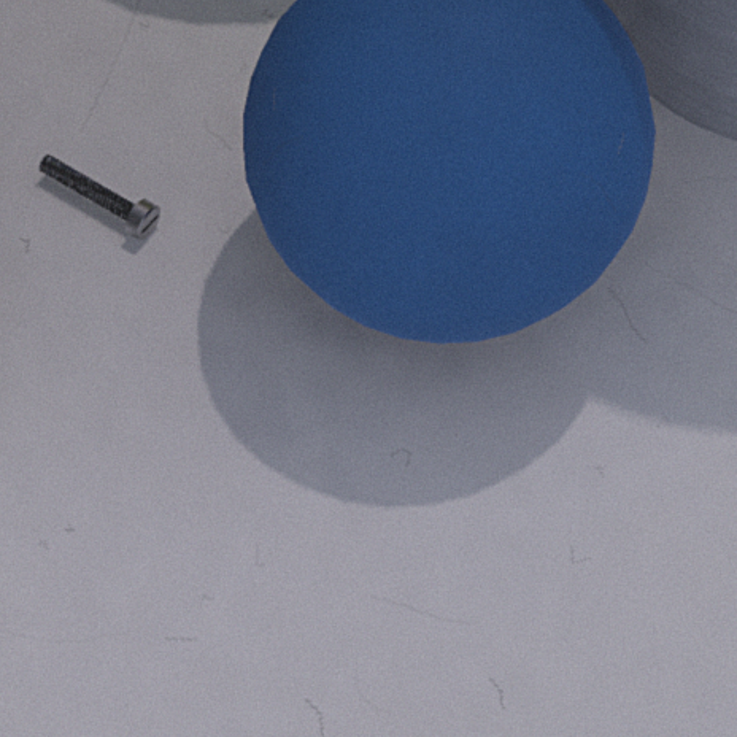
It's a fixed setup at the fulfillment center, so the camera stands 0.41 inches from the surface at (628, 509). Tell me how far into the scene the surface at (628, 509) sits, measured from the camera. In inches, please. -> I think there's been a mix-up: it looks like 16 inches, not 0.41 inches.
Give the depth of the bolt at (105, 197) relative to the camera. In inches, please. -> 17 inches
